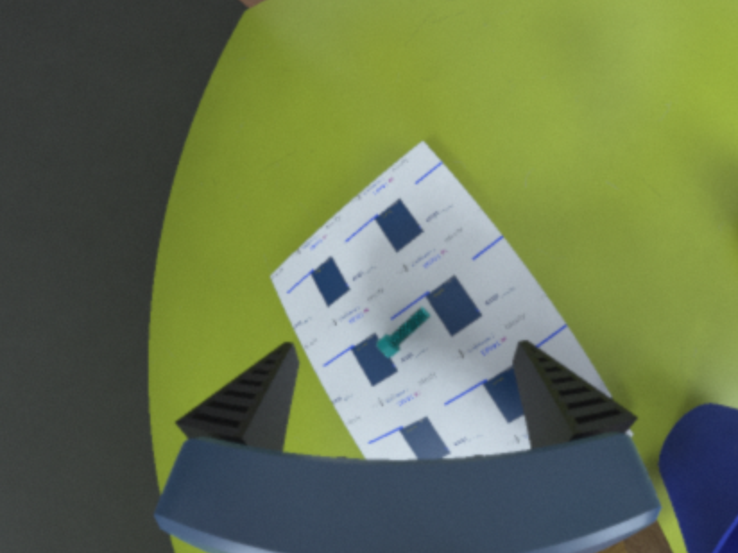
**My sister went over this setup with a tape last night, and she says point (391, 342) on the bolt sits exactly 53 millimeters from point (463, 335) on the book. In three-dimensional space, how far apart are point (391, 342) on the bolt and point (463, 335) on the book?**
53 millimeters.

